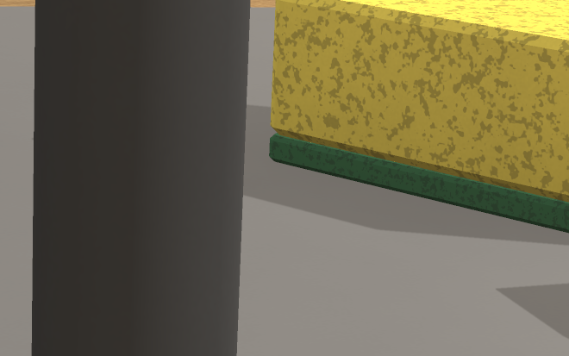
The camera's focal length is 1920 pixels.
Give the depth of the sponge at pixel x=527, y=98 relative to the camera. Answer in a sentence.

Its depth is about 0.383m.

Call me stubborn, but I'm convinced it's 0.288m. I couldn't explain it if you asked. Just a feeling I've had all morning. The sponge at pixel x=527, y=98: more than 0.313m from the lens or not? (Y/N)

Y

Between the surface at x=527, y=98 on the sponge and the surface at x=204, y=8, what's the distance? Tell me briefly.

0.216m or so.

